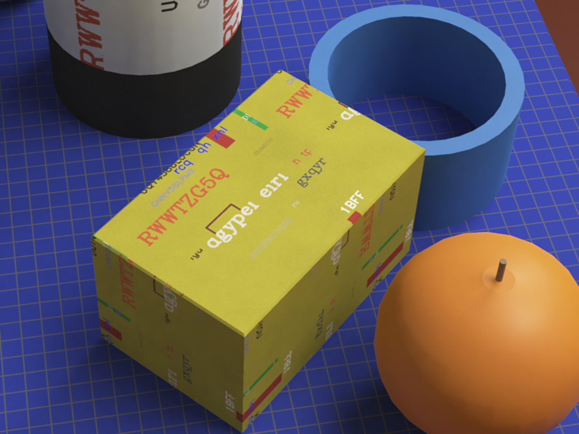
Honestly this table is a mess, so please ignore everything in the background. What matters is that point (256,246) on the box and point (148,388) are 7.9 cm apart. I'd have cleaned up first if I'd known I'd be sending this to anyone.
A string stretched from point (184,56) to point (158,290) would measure 13.5 cm.
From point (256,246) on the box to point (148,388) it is 7.9 cm.
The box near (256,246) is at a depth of 50.8 cm.
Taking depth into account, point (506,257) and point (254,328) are 9.4 cm apart.
